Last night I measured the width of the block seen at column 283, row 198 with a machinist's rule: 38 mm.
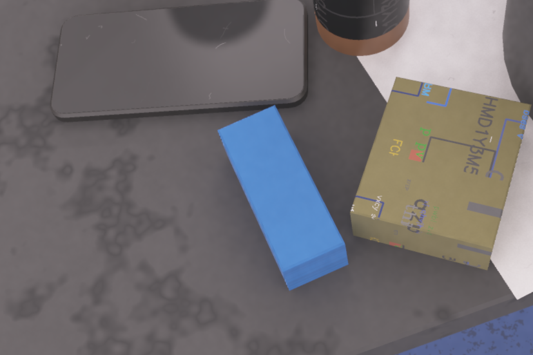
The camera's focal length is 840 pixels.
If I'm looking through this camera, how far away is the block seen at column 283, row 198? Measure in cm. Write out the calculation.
True size ≈ 3.8 cm (given)
Opposite edges: (252, 211), (313, 183)
Apparent size = sqrt((313 - 252)^2 + (211 - 183)^2) = 67 px
Depth = focal length * true size / apparent size = 840 * 3.8 / 67 = 47.6 cm
